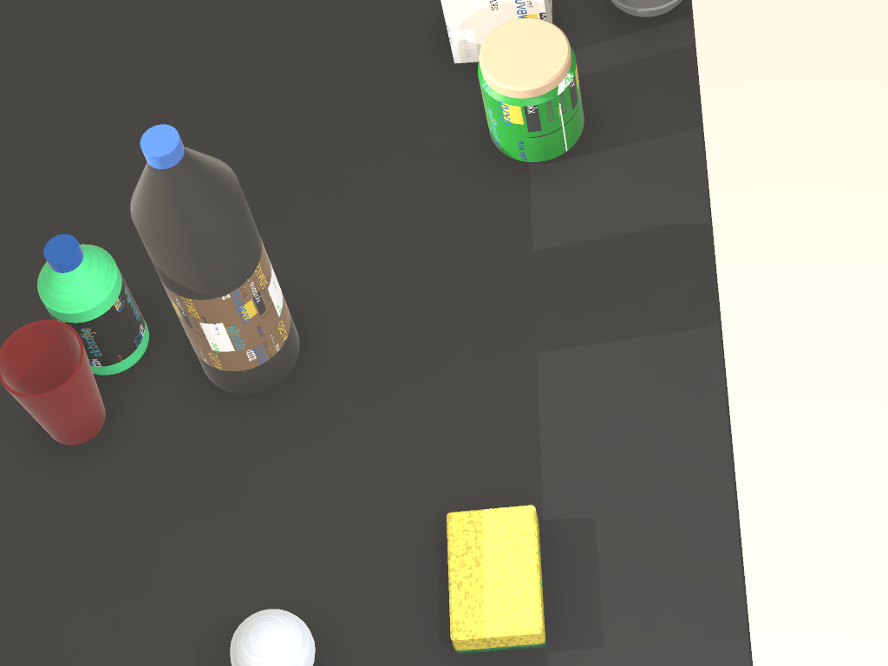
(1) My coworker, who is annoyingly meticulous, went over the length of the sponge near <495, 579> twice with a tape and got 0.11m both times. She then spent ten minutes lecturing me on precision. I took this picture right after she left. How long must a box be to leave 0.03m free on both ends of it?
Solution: 0.17m.
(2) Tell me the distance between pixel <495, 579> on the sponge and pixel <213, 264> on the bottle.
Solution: 0.32m.
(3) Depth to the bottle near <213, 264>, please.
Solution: 1.58m.
